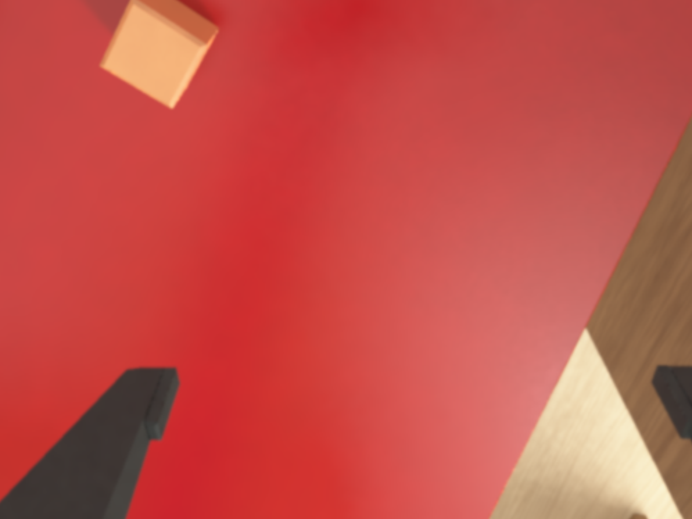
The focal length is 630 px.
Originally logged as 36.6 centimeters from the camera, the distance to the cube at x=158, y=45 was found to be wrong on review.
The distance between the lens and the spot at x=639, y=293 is 80.3 centimeters.
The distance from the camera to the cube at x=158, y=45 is 19.4 centimeters.
